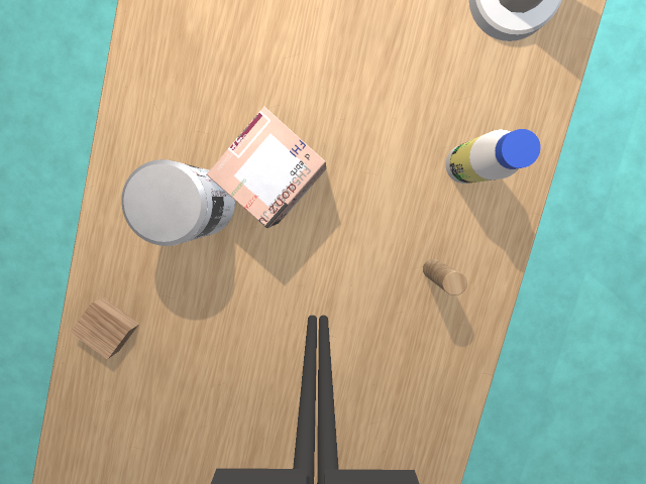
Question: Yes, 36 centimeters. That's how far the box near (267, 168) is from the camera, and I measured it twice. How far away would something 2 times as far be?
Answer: 72 centimeters

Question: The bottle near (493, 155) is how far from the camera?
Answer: 33 centimeters

